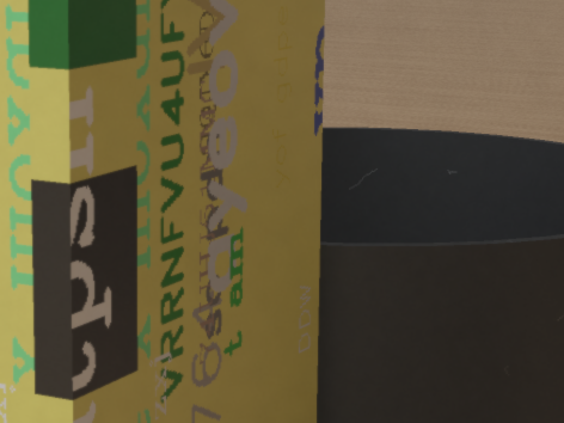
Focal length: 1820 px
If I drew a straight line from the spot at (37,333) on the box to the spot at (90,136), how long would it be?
Looks like 33 mm.
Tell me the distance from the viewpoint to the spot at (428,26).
About 1920 mm.
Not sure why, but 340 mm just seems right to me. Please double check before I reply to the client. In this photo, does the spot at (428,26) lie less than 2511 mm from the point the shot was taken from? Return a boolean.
True
